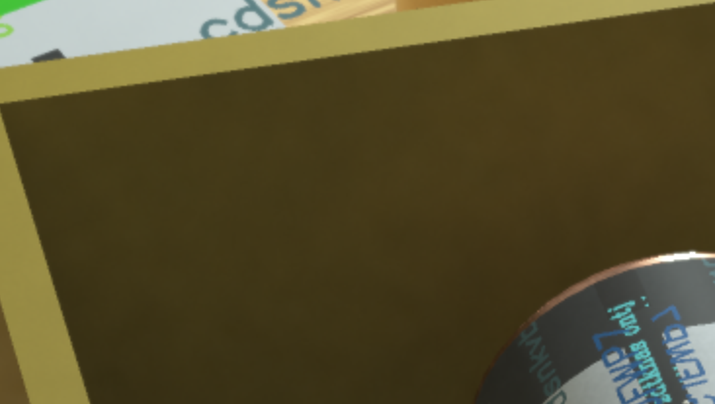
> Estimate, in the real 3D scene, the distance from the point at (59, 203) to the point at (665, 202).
My estimate is 94 mm.
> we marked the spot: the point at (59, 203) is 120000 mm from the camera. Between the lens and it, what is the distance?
It looks closer to 567 mm, so I'd double-check that 120000 mm.
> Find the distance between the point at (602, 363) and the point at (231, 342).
That's roughly 72 mm.
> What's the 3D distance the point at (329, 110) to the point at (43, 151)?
41 mm or so.
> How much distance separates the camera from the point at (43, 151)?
Somewhere near 560 mm.
